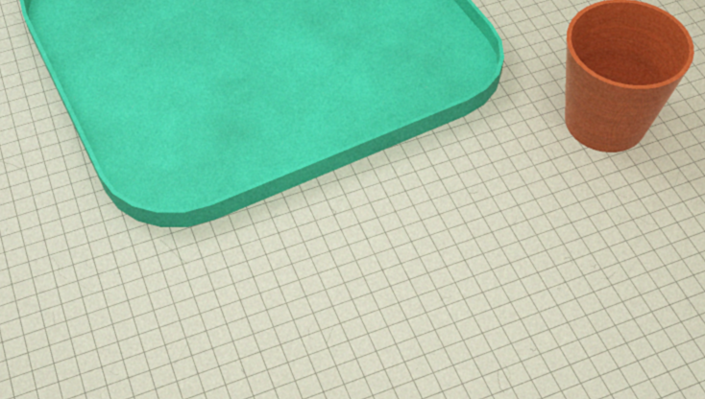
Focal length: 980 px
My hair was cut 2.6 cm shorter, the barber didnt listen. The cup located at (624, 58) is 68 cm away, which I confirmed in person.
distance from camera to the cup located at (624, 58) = 68 cm
